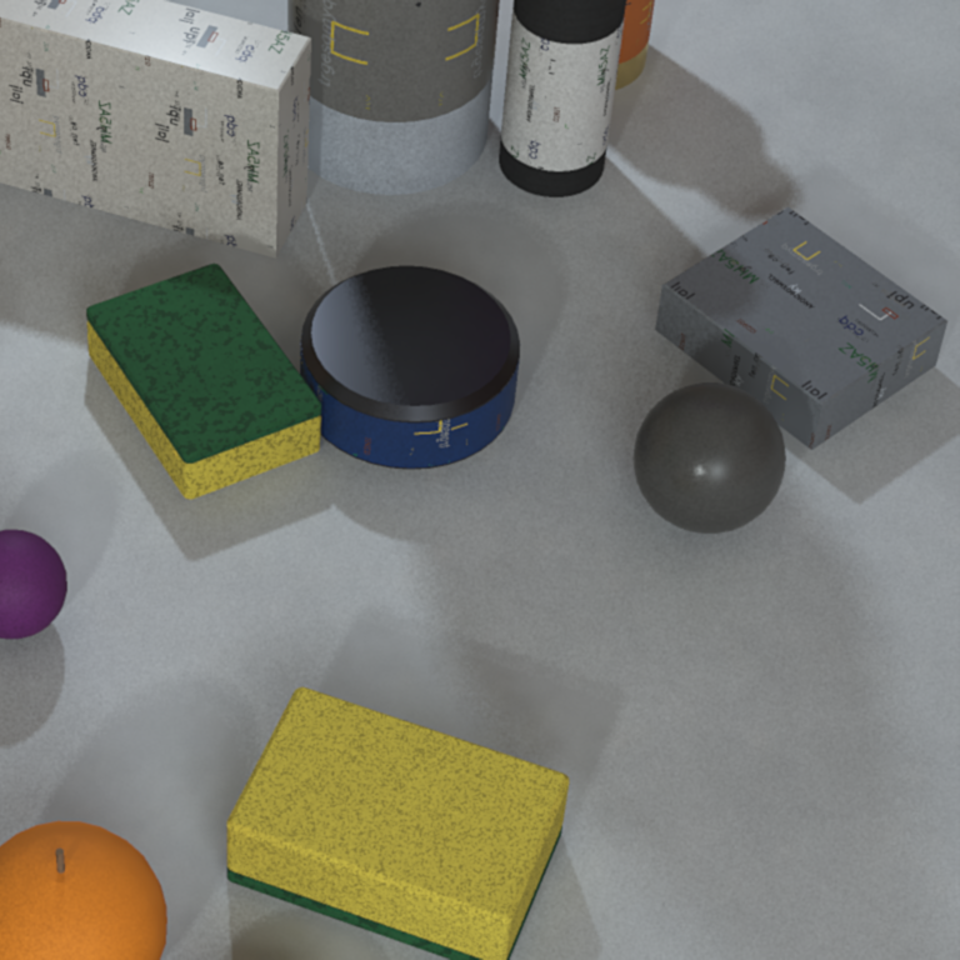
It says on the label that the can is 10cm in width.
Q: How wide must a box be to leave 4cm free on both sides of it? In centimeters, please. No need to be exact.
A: 18cm
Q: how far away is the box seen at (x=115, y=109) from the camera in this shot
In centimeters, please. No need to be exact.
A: ~133cm
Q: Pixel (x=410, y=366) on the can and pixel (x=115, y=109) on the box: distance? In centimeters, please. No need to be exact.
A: ~20cm
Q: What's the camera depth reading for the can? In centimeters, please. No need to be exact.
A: ~126cm
